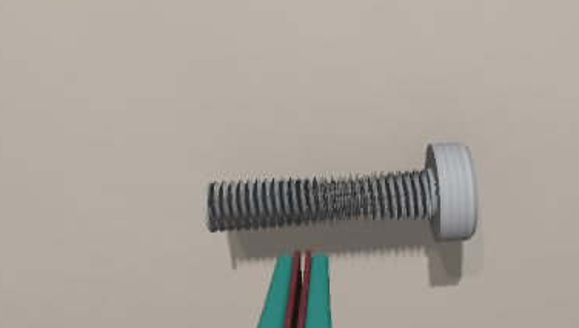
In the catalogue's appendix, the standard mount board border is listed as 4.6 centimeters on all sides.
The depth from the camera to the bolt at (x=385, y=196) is 17.5 centimeters.
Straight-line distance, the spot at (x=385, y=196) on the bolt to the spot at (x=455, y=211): 2.1 centimeters.
